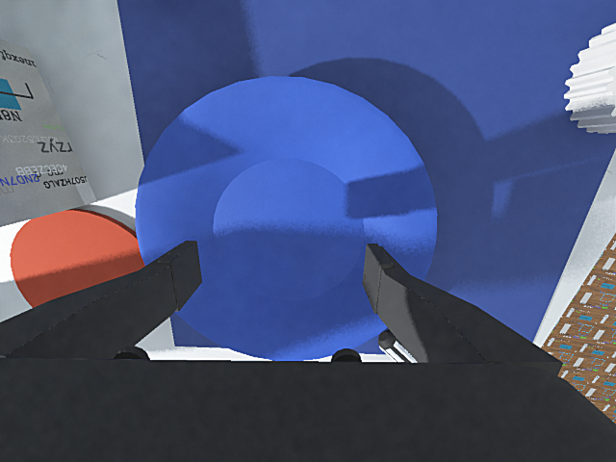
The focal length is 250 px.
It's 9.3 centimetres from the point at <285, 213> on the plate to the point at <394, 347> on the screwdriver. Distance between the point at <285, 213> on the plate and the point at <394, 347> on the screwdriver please 9.3 centimetres.
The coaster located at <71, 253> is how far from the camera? 12.5 centimetres.
